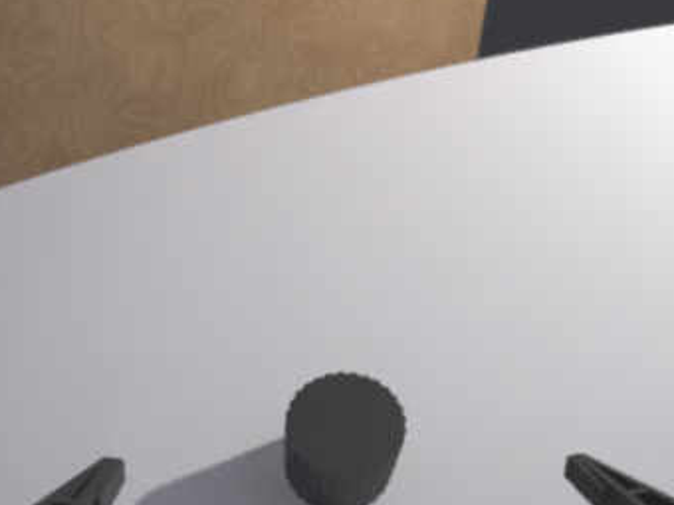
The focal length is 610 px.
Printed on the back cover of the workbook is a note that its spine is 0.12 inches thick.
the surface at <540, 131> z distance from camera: 13.3 inches
